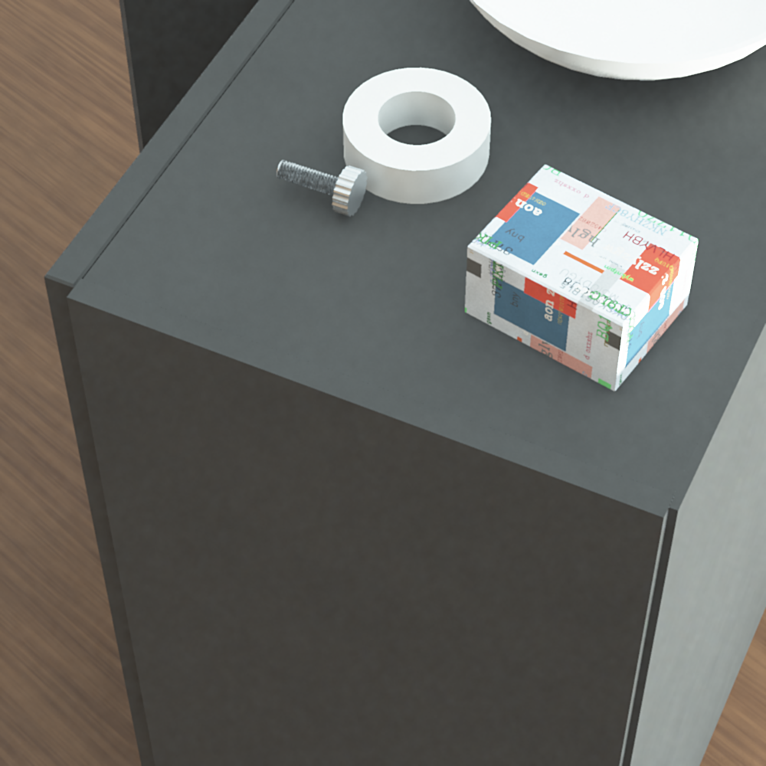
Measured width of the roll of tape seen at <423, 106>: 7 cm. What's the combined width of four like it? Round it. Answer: 28 cm
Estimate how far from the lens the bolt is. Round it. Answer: About 95 cm
